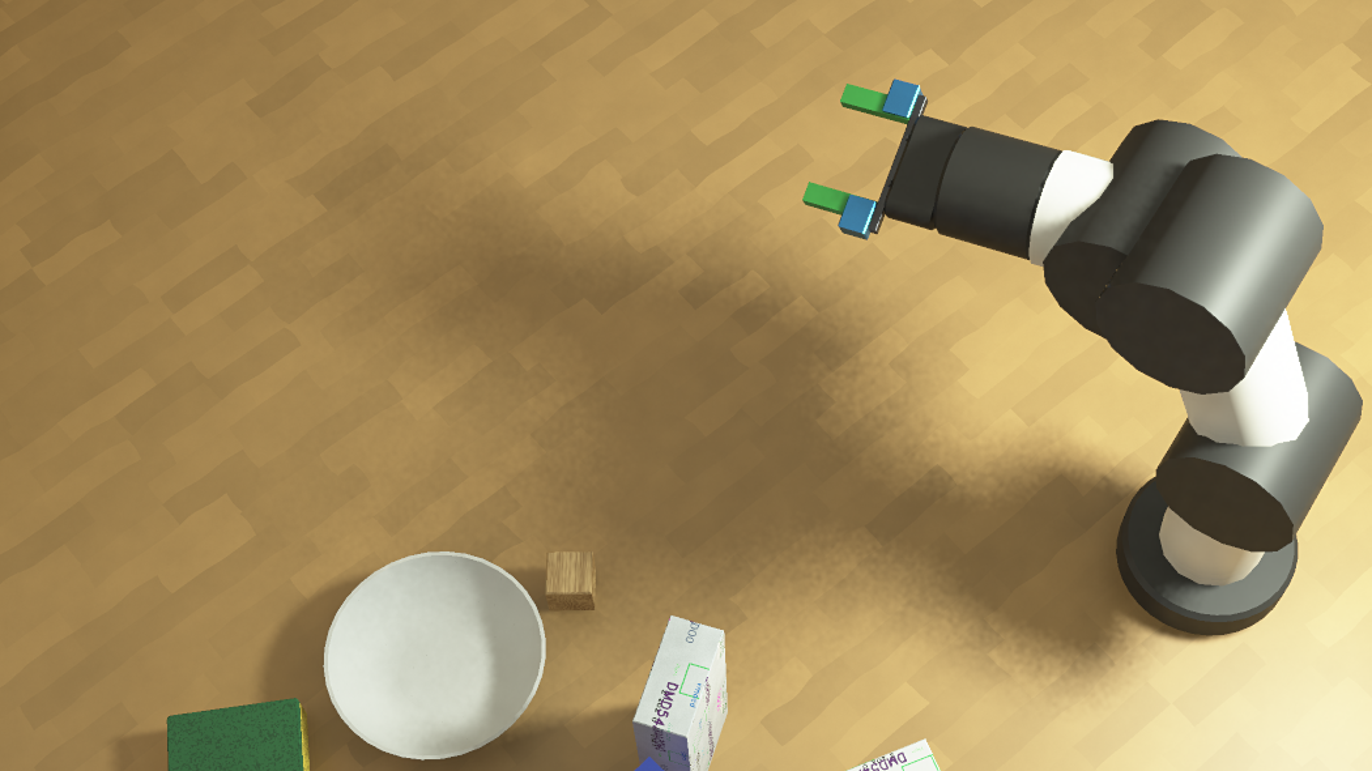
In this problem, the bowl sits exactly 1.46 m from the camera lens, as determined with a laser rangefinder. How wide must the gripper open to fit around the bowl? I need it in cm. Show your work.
Depth = 146.0 cm (given)
Opposite edges: (324, 655), (545, 655)
Span in the image = 545 - 324 = 221 px
Focal length: about 1940 px
True span = depth * span in the image / focal length = 146.0 * 221 / 1940 = 16.6 cm
